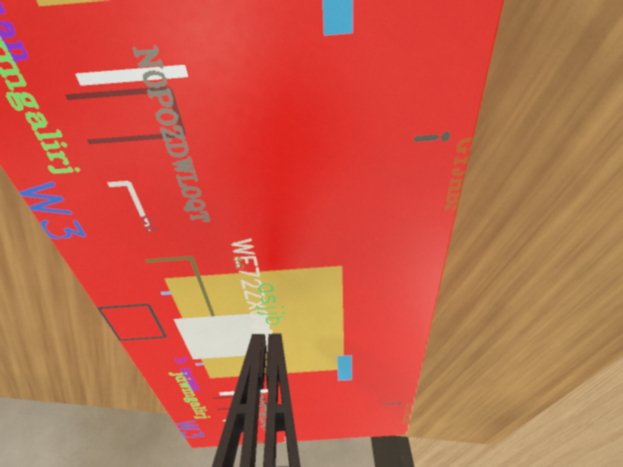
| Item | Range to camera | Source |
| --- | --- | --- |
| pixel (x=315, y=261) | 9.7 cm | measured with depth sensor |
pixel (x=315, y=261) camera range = 9.7 cm.
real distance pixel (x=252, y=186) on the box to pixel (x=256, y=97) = 1.9 cm.
